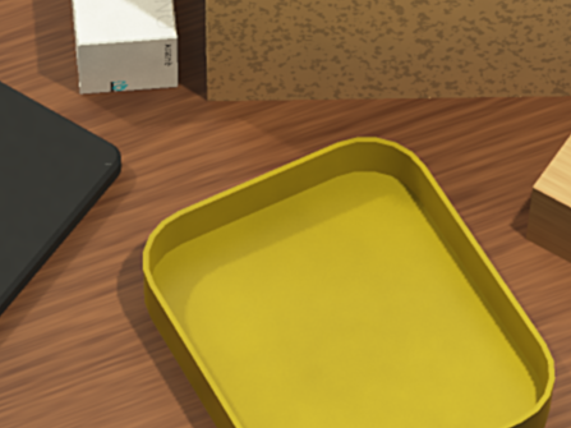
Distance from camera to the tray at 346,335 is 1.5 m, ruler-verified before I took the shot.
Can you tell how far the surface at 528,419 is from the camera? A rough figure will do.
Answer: 1.5 m
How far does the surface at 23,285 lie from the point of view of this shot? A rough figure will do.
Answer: 1.5 m
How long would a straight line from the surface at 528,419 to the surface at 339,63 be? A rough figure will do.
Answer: 0.2 m
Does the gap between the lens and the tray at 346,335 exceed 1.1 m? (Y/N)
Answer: Y
